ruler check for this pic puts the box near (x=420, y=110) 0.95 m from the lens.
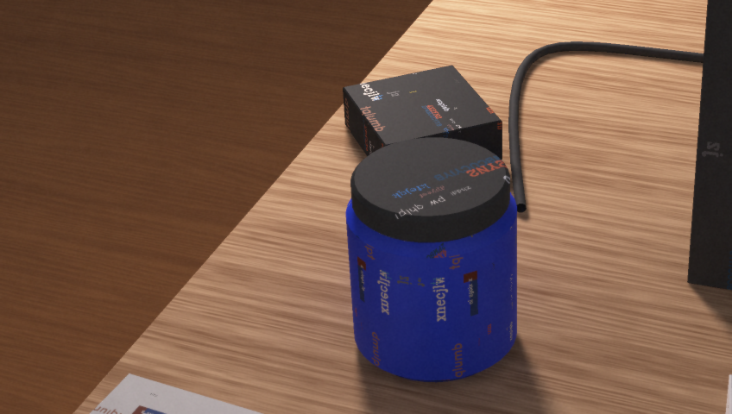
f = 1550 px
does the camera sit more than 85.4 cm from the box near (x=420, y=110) Yes.
